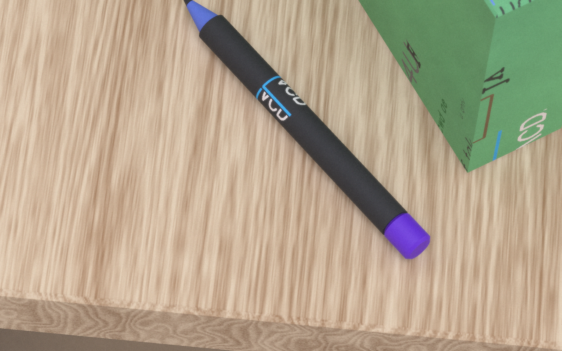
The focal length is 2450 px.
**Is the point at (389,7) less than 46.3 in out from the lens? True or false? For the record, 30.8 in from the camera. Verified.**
True

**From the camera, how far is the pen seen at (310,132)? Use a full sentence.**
In camera coordinates, the pen seen at (310,132) has a depth of 30.6 in.

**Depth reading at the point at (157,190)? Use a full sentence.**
The camera is separated from the point at (157,190) by 30.6 in.

